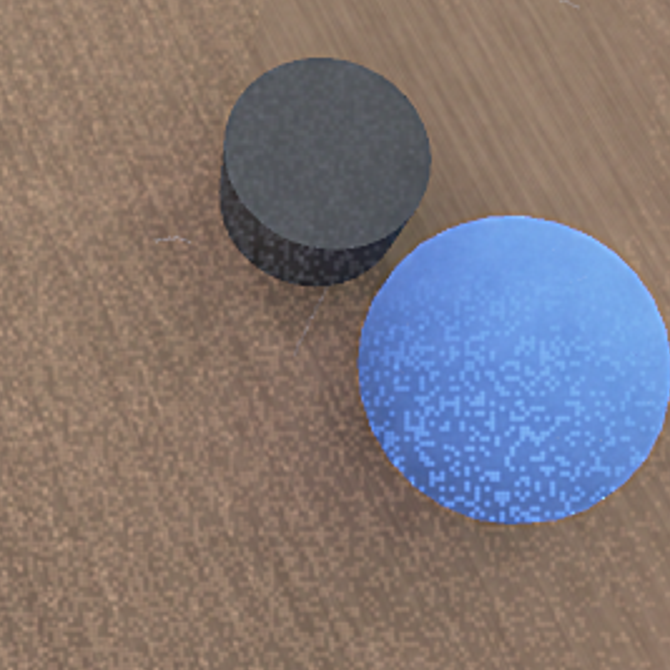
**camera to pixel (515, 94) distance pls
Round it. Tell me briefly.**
Estimated at 0.25 metres.

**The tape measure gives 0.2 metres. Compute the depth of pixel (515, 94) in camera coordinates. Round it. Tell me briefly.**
0.2 metres.

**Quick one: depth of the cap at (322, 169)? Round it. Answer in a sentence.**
The camera is 0.16 metres from the cap at (322, 169).

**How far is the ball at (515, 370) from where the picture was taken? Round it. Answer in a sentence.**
That's 0.13 metres.

